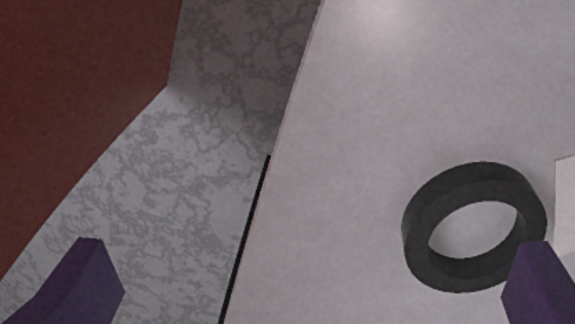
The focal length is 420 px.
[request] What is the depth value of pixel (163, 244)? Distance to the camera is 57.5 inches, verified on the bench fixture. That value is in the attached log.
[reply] 57.5 inches.
